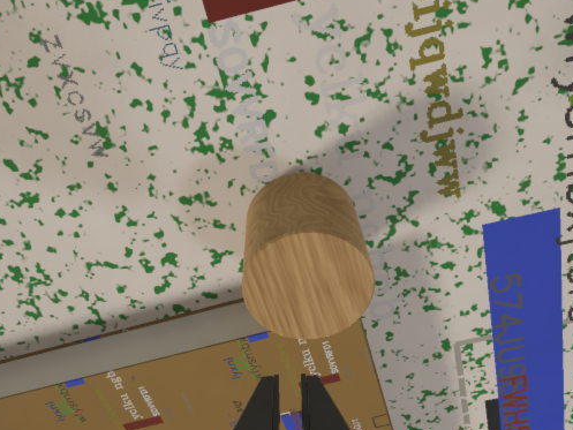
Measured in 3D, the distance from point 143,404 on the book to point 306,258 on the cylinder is 0.12 m.
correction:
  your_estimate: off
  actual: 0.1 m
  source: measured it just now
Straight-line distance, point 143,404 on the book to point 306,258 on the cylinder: 0.1 m.
